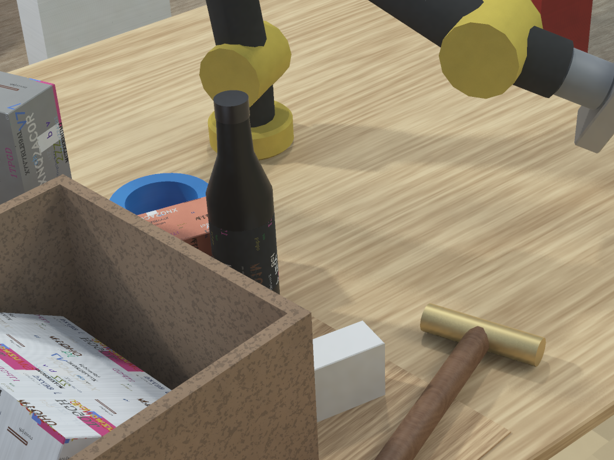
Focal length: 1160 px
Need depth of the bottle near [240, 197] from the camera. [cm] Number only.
101
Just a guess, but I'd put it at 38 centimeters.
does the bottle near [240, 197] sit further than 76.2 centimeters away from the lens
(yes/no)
yes
